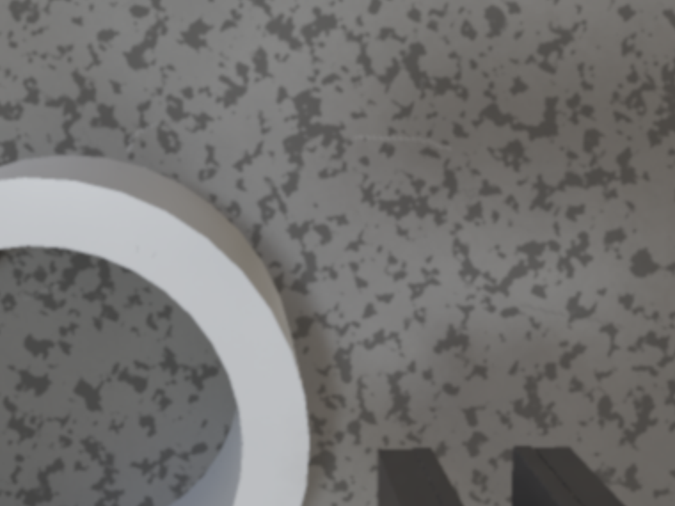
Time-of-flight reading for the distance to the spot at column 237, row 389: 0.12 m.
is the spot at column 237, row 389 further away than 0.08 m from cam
yes
